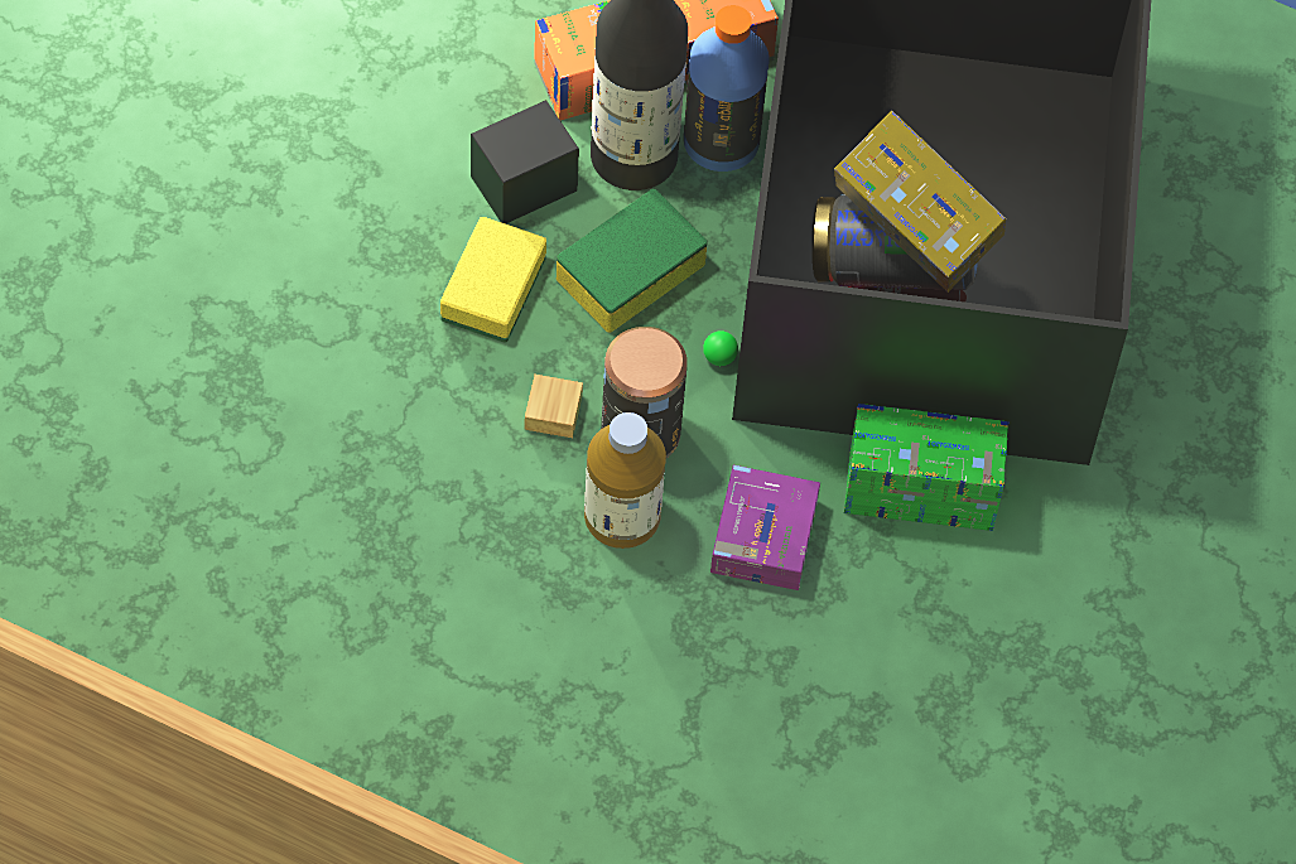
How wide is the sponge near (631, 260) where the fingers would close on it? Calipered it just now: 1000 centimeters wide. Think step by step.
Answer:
1000 centimeters can't be right, so I'll go by the picture.
Distance ≈ 322.0 cm
Edge pixels: (604, 222), (658, 297)
Apparent span = sqrt((658 - 604)^2 + (297 - 222)^2) = 92 px
Focal length ≈ 3830 px
True span = distance * apparent span / focal length = 322.0 * 92 / 3830 = 7.7 cm
